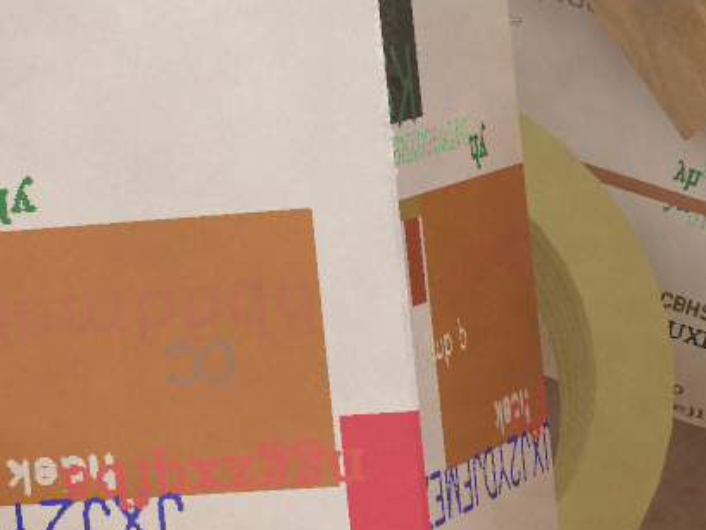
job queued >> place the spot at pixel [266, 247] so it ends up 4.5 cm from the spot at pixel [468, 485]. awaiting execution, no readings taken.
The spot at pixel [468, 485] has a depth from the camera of 81.5 cm.
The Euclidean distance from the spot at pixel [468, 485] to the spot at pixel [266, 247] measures 4.8 cm.
